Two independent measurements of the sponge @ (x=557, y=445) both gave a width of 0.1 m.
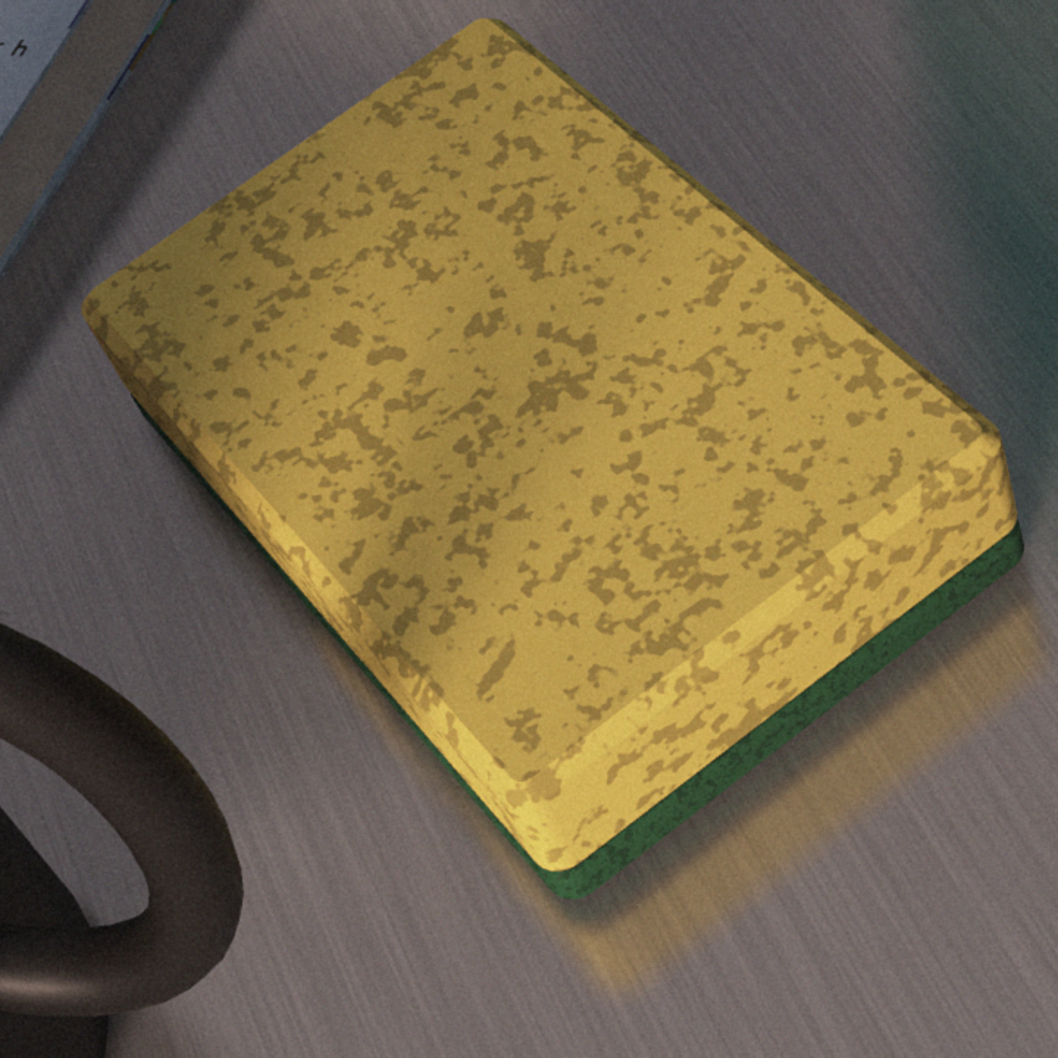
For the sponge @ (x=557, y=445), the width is 0.1 m.
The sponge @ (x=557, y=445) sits 0.45 m from the camera.
